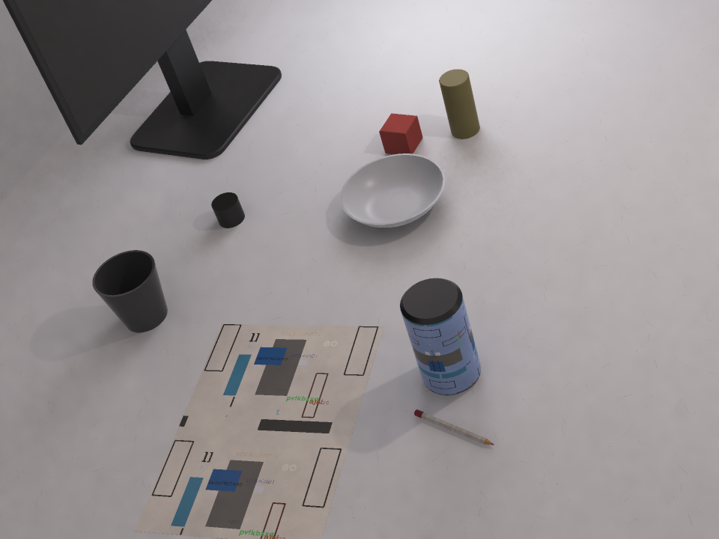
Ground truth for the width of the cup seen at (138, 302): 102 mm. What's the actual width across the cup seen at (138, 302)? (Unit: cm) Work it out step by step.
Physical size ≈ 10.2 cm (as stated)
No estimate is needed, so the answer is 10.2 cm.
